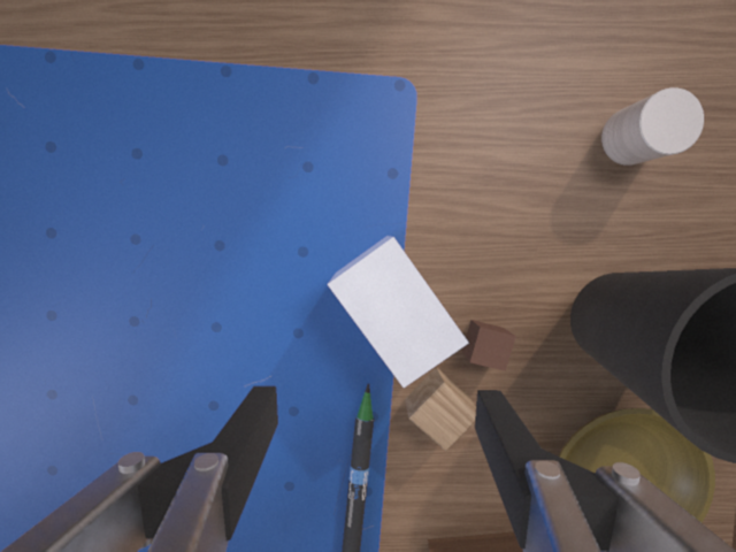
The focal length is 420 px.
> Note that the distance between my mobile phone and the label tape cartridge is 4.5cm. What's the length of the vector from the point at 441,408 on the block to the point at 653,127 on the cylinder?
16.5cm
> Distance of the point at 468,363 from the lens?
23.3cm
